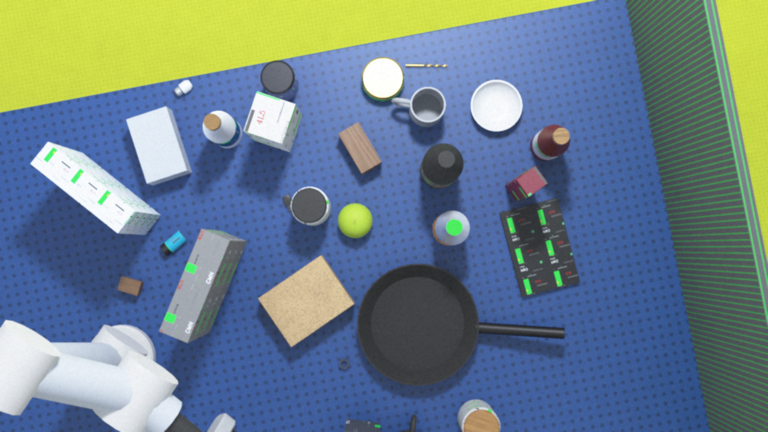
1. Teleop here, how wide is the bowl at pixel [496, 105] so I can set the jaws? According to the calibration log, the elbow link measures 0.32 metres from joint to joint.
Roughly 0.1 metres.
